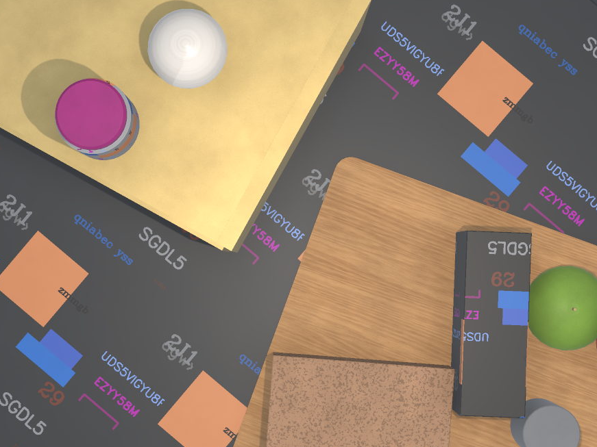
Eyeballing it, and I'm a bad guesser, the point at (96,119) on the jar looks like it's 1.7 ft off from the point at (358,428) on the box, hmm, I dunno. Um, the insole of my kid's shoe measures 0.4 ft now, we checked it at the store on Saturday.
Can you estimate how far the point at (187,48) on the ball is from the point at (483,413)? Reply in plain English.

As the crow flies, the point at (187,48) on the ball to the point at (483,413) is 1.5 ft.

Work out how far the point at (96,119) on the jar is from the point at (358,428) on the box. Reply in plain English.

The point at (96,119) on the jar and the point at (358,428) on the box are 1.5 ft apart.

